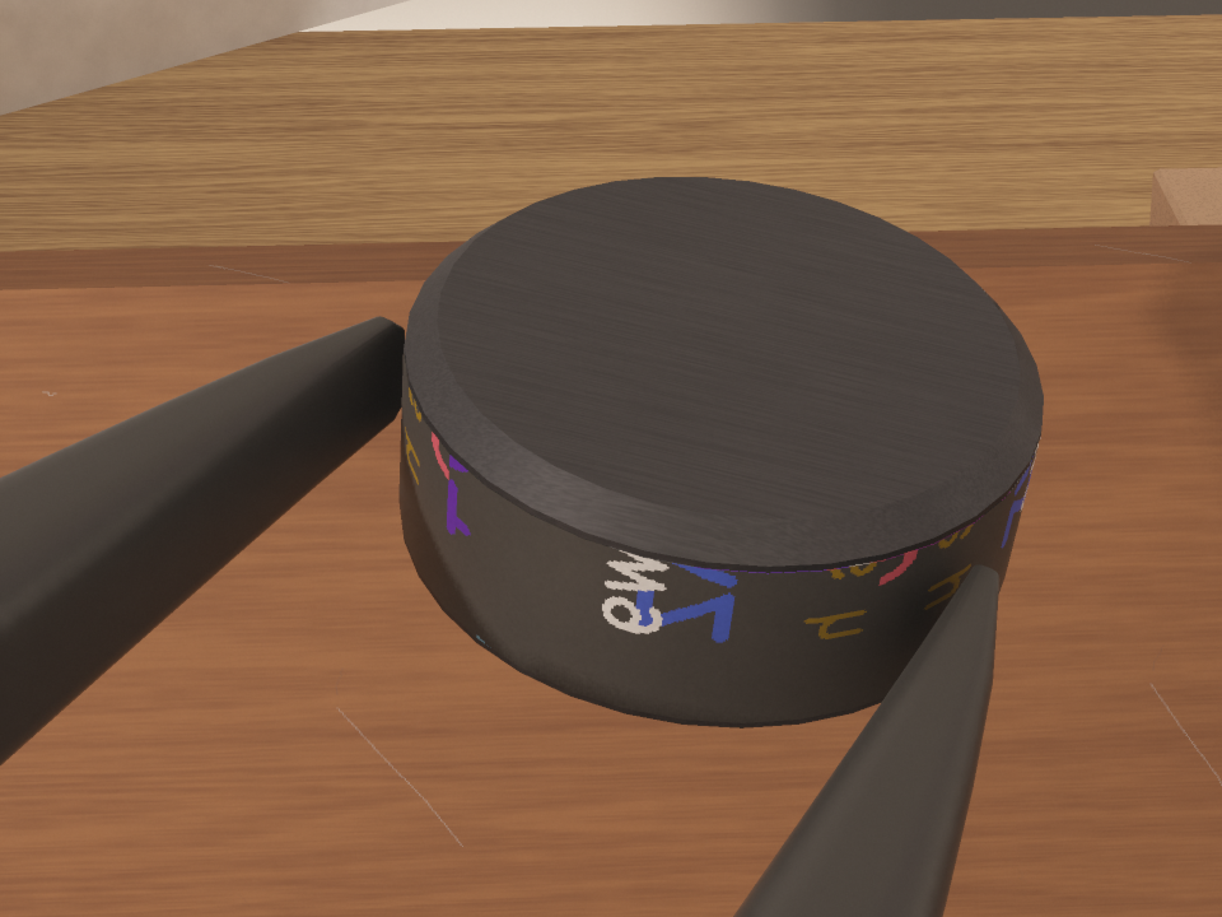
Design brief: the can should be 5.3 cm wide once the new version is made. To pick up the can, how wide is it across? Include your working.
Distance from the camera: about 28.1 cm
Opposite edges: (401, 431), (1031, 473)
Apparent size = sqrt((1031 - 401)^2 + (473 - 431)^2) = 631 px
Focal length: about 2200 px
True size = distance from the camera * apparent size / focal length = 28.1 * 631 / 2200 = 8.1 cm
